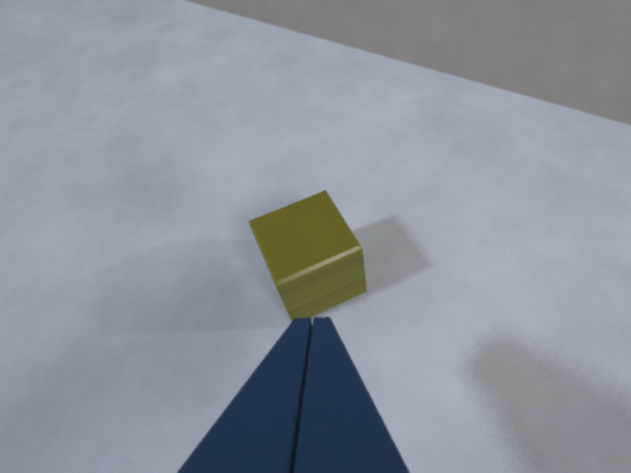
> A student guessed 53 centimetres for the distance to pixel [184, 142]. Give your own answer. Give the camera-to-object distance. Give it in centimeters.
That's 29.2 centimetres.
